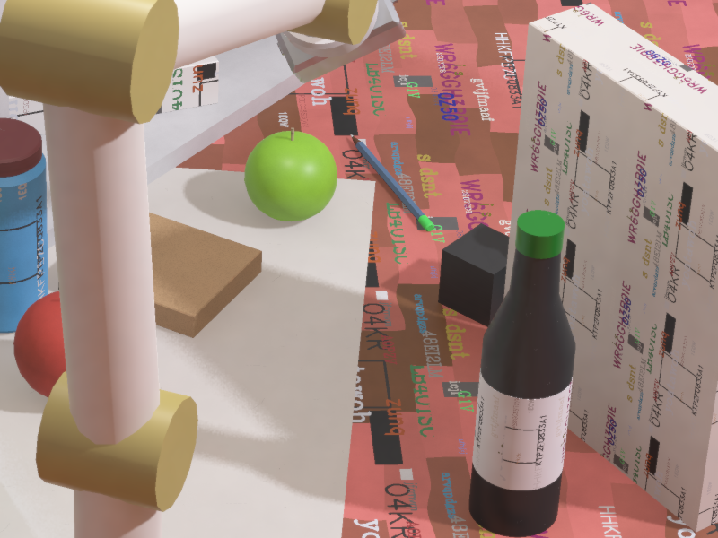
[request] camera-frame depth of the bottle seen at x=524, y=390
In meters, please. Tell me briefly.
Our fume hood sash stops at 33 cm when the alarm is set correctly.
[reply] That's 1.88 m.
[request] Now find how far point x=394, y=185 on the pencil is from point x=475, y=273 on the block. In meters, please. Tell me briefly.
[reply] Somewhere around 0.18 m.
